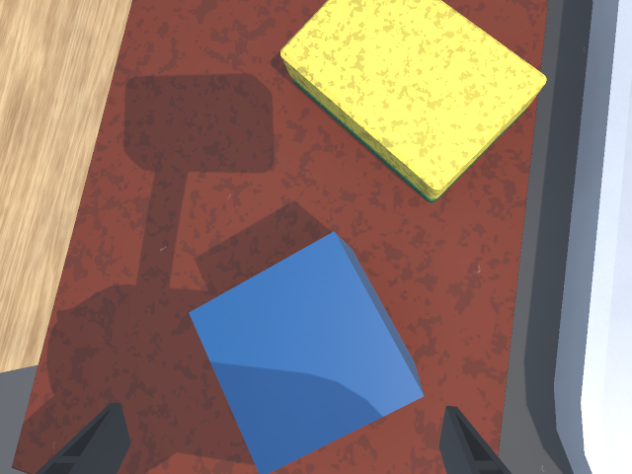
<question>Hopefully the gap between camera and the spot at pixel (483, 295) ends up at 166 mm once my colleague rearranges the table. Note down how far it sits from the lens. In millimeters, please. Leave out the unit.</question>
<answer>164</answer>
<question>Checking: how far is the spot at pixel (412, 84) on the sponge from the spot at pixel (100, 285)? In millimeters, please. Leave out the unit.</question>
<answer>172</answer>
